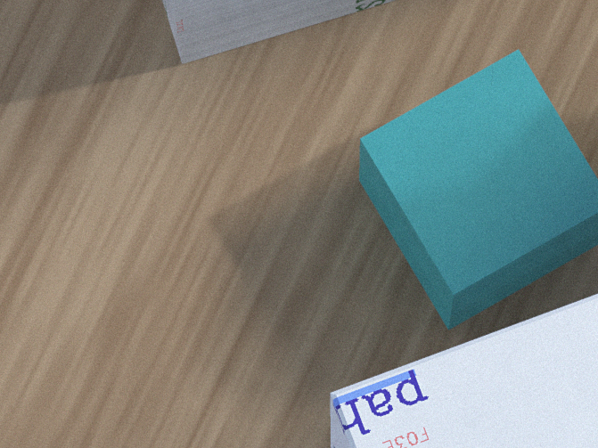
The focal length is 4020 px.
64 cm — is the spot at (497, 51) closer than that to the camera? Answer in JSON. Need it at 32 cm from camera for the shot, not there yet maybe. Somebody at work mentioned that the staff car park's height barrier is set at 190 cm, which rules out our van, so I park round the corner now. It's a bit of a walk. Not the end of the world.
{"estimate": false}
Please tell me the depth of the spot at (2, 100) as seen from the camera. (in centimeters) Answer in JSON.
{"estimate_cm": 98}
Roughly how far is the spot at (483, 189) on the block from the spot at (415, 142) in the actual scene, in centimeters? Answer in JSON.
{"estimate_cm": 2}
